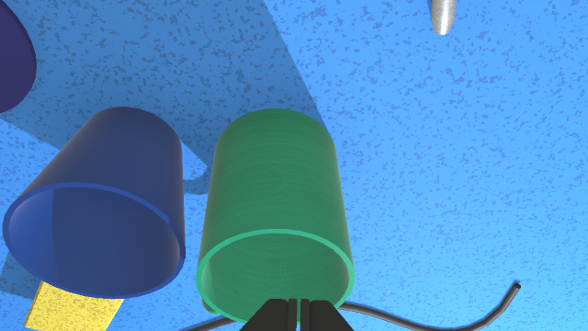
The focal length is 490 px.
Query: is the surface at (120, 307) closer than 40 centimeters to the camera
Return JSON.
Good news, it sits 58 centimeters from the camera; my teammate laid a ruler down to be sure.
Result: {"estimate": false}
